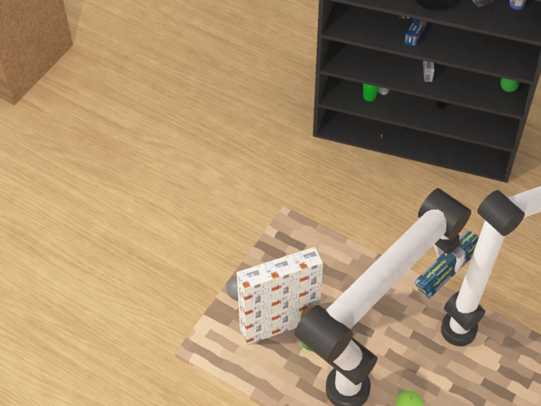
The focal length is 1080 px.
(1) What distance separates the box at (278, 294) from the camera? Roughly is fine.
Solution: 9 feet
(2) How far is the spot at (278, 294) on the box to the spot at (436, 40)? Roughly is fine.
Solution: 5 feet
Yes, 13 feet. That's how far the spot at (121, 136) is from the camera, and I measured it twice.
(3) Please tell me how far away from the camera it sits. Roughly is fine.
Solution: 13 feet
